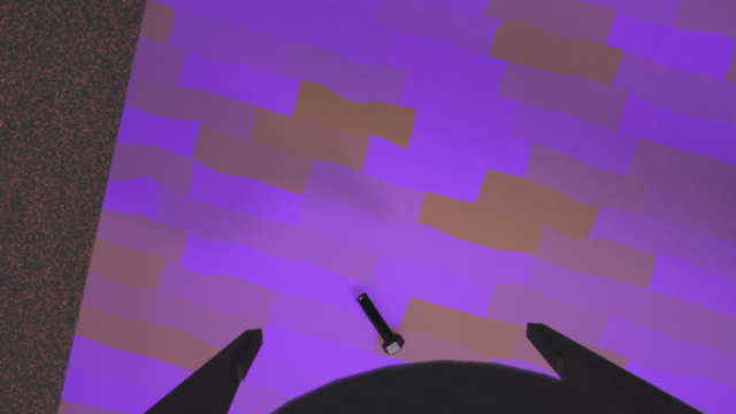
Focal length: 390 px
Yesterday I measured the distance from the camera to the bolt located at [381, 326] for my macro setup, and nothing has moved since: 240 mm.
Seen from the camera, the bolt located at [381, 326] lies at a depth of 240 mm.
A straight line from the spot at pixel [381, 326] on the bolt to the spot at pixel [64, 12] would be 1408 mm long.
